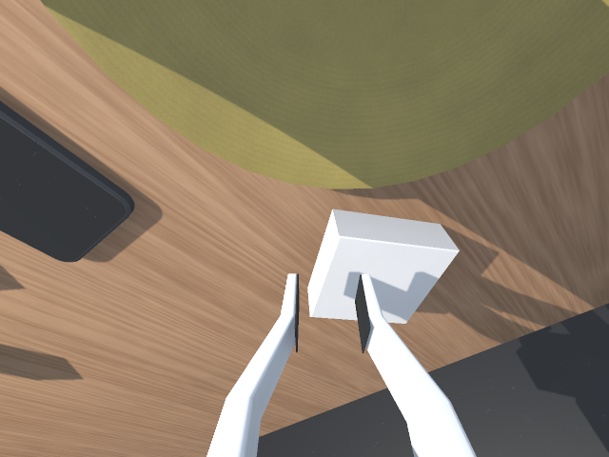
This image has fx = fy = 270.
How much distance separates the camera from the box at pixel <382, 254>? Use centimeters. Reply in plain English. Somewhere near 15.9 centimeters.
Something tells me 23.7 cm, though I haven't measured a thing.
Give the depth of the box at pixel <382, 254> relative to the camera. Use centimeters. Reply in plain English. I'd say 15.9 centimeters.
